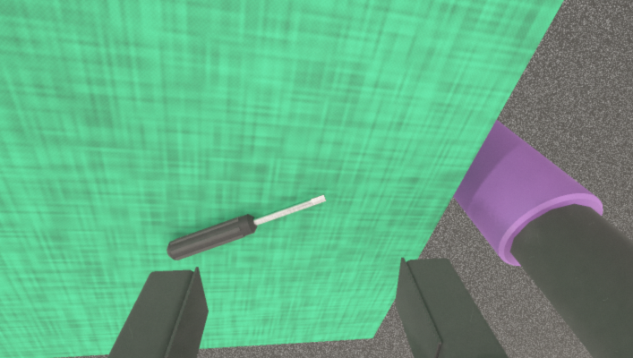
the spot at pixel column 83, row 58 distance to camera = 161mm
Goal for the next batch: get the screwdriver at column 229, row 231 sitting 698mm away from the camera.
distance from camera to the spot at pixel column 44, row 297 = 263mm
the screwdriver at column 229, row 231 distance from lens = 234mm
